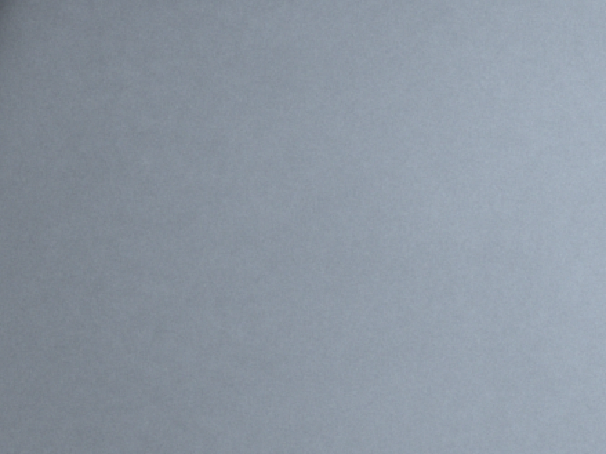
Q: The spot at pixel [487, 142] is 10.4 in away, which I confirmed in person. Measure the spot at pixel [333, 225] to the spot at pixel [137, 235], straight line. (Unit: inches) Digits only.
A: 1
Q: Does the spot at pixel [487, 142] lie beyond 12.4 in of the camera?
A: no
